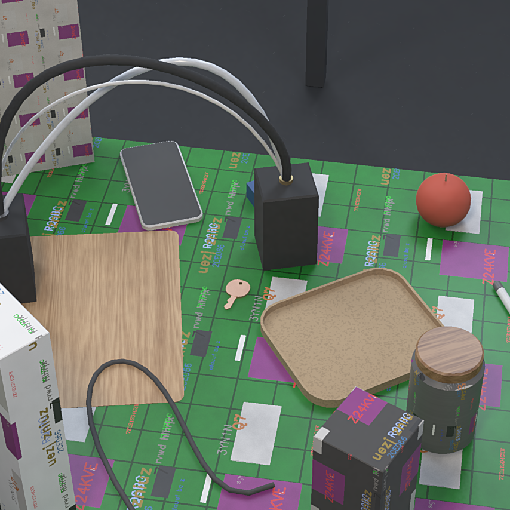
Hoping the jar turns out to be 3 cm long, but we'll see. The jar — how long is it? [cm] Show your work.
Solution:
Depth ~ 144.0 cm
Endpoints: (434, 453), (453, 326)
Size in the image = sqrt((453 - 434)**2 + (453 - 326)**2) = 128 px
Focal length ~ 1400 px
Real size = depth * size in the image / focal length = 144.0 * 128 / 1400 = 13.2 cm
